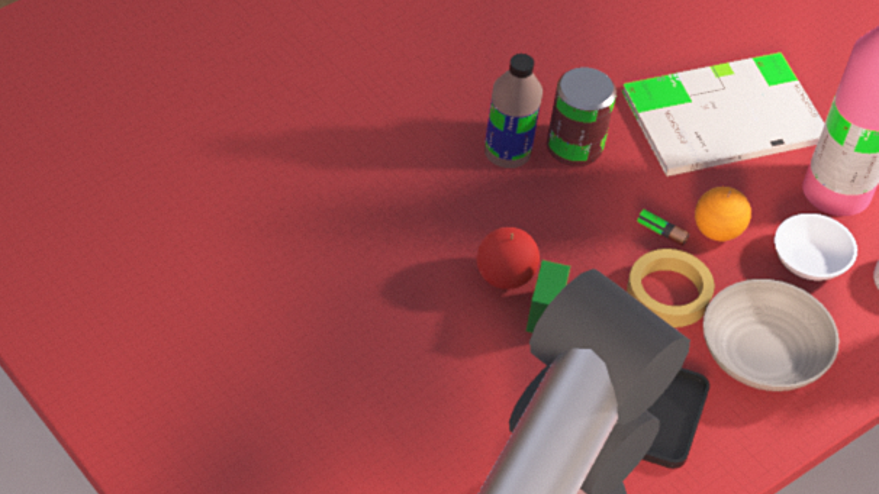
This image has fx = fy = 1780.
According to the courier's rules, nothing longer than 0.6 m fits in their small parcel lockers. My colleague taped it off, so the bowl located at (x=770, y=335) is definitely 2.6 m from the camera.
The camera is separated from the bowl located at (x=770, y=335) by 2.6 m.
